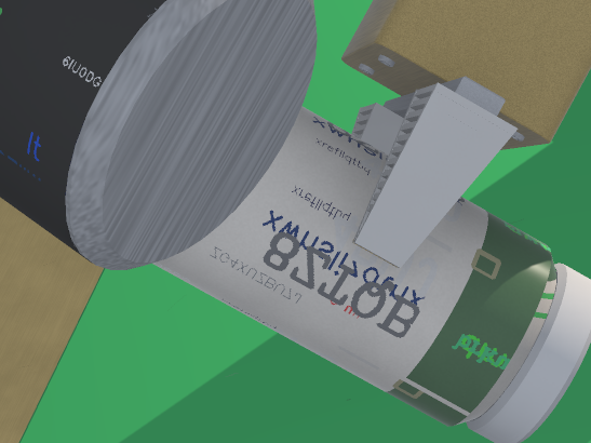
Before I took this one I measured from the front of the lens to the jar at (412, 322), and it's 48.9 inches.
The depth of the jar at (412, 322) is 48.9 inches.
